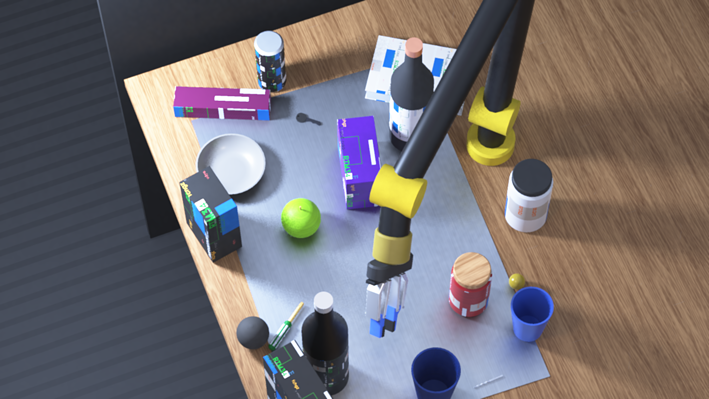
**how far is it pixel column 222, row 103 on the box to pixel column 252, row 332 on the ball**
About 1.5 feet, straight-line.

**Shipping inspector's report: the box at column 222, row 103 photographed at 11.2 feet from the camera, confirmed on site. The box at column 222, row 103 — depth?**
According to the information above, 11.2 feet.

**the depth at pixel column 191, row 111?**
It's 11.2 feet away.

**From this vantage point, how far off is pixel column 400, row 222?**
That's 9.8 feet.

